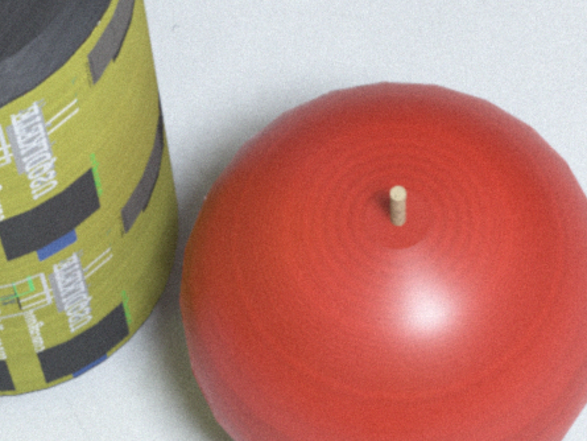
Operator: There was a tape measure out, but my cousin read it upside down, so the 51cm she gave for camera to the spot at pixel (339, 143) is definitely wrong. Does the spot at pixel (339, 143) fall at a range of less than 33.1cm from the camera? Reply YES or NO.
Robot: NO
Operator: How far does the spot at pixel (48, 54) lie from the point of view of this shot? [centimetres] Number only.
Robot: 41.6
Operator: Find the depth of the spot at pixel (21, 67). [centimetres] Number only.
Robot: 41.5
